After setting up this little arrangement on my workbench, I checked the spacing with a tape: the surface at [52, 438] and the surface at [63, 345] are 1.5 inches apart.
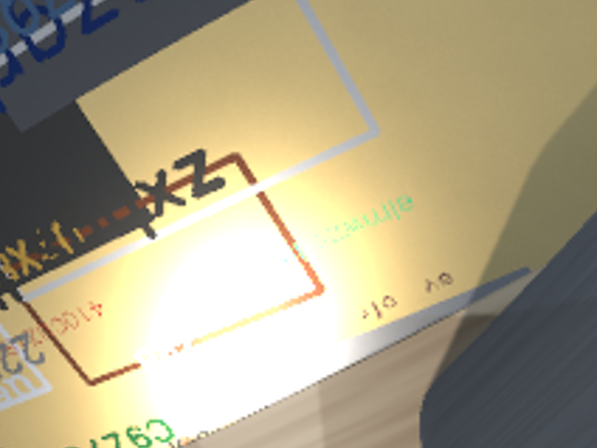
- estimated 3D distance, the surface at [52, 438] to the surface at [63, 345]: 1.5 inches
